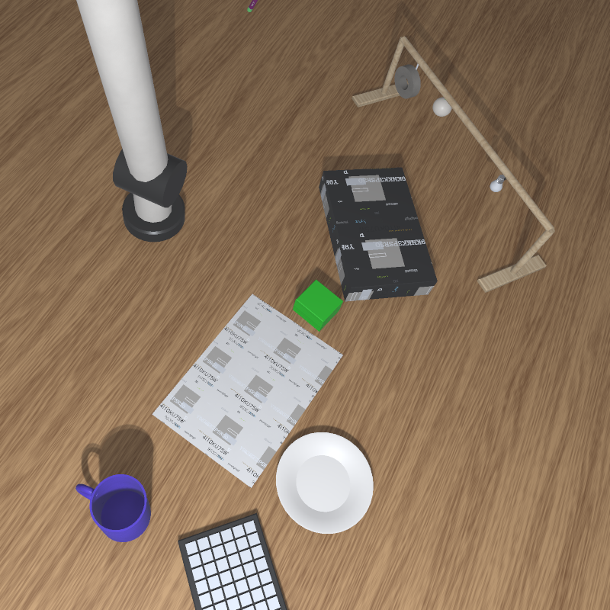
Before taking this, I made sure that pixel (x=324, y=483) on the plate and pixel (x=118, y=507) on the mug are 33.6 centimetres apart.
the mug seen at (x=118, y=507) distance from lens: 99.4 centimetres
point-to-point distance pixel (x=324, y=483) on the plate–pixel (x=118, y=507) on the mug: 33.6 centimetres
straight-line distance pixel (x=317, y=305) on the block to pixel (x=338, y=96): 59.7 centimetres
